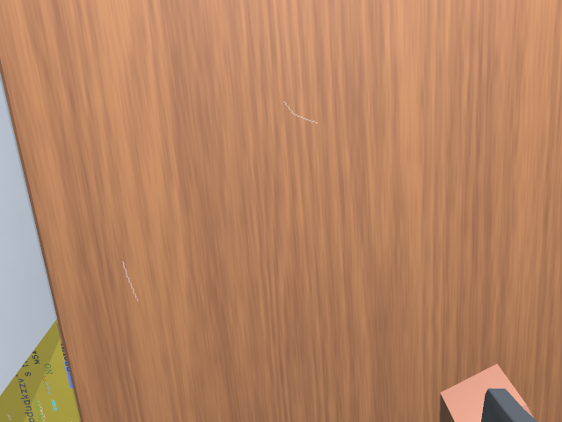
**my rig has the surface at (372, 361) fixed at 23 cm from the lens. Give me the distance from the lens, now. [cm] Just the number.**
23

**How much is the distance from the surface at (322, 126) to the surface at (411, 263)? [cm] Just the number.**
6.6

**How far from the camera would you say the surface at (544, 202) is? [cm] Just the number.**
21.1

